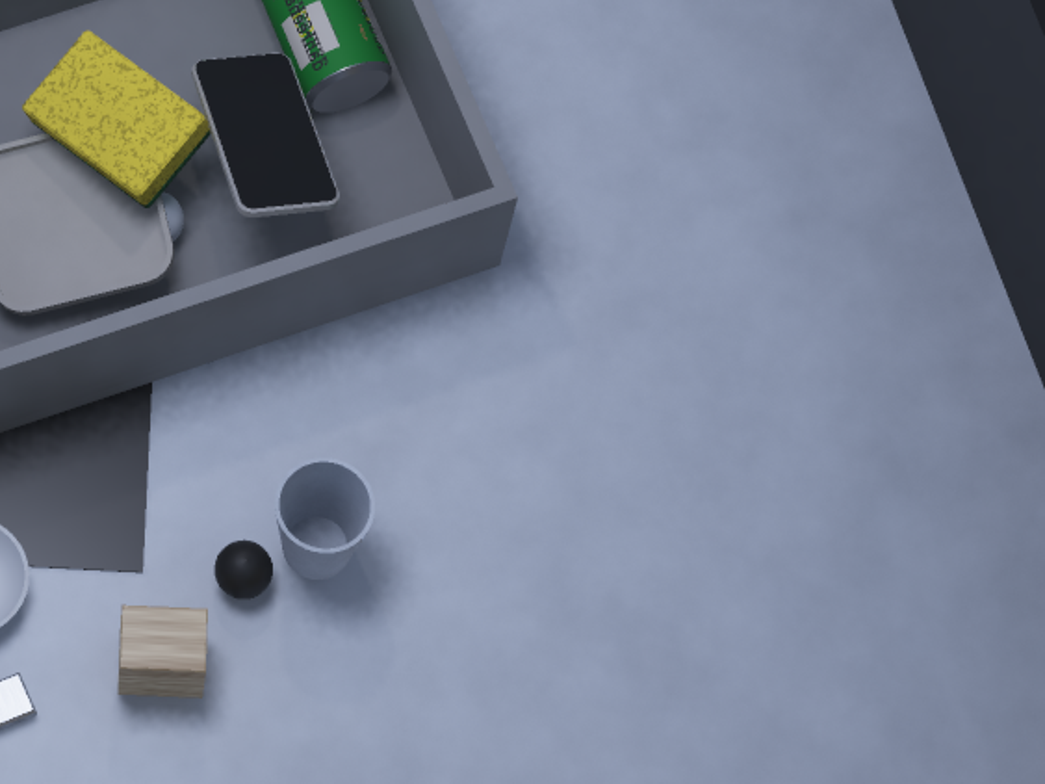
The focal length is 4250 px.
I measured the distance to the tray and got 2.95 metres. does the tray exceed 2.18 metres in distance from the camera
Yes.
